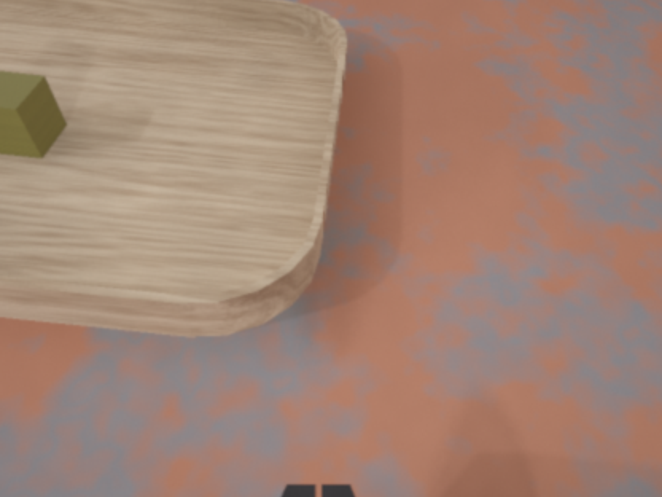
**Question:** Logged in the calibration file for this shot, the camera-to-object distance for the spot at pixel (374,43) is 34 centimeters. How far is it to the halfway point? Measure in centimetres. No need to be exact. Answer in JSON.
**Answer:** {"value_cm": 17}

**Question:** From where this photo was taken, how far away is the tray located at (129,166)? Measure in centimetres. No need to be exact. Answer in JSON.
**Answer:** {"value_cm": 24}

